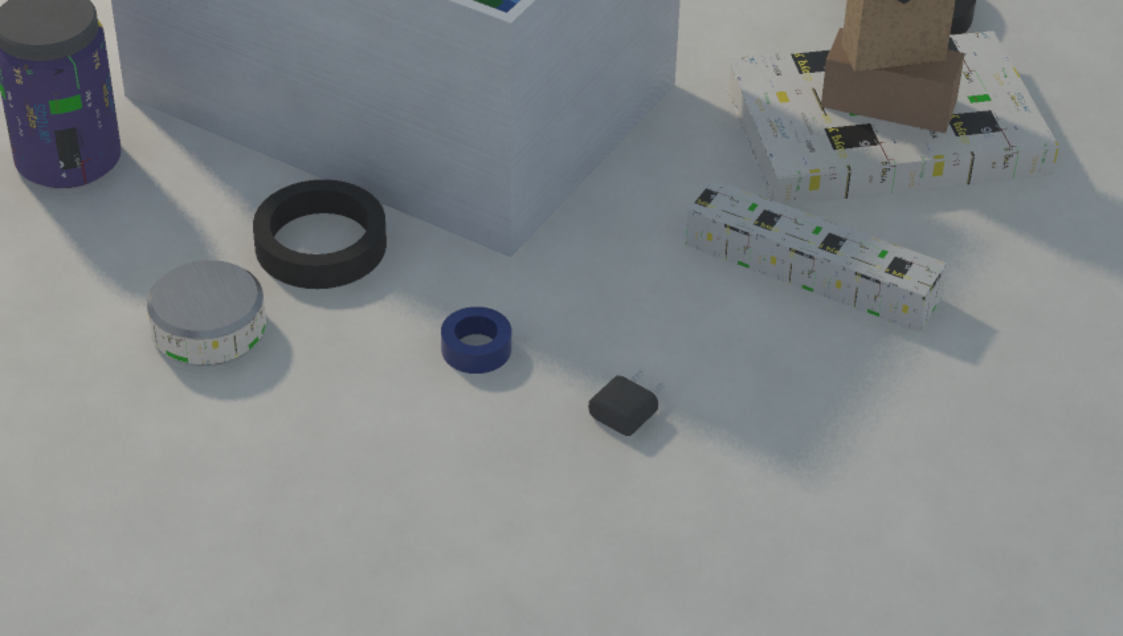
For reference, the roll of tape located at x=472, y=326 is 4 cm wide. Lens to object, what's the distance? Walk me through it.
Physical size ≈ 4.0 cm (from the question)
Edge pixels: (441, 339), (510, 339)
Size in pixels = 510 − 441 = 69 px
Focal length ≈ 2260 px
Distance from the camera = focal length × physical size / size in pixels = 2260 × 4.0 / 69 = 131.0 cm
